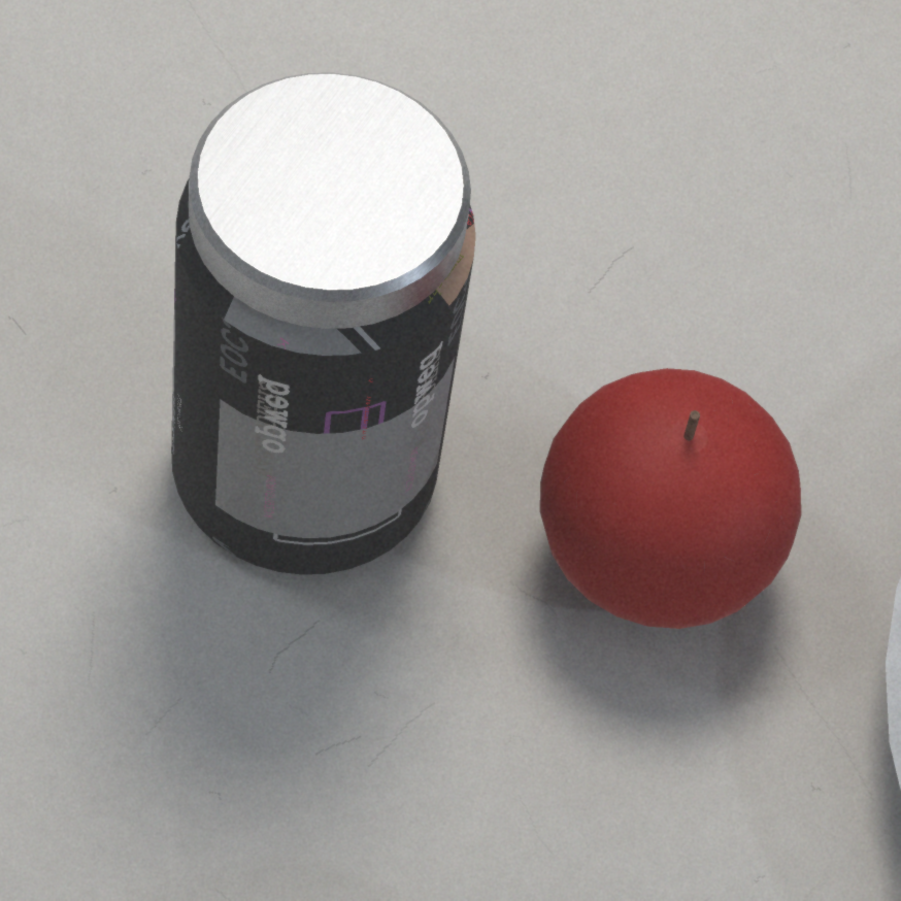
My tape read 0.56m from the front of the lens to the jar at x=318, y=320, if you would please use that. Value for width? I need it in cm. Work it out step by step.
Depth ≈ 56.0 cm (as stated)
Edges: (174, 299), (458, 347)
Span in the image = √((458 - 174)² + (347 - 299)²) = 288 px
Focal length ≈ 3030 px
Real span = depth × span in the image / focal length = 56.0 × 288 / 3030 = 5.3 cm
